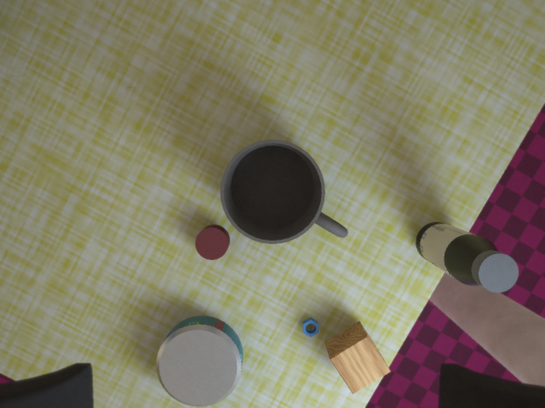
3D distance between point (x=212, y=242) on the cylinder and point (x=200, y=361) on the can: 11.8cm
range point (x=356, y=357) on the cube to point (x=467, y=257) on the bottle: 15.1cm
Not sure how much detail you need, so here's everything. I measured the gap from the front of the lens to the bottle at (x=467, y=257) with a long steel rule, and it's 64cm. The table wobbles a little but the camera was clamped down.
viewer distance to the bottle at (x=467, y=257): 64cm
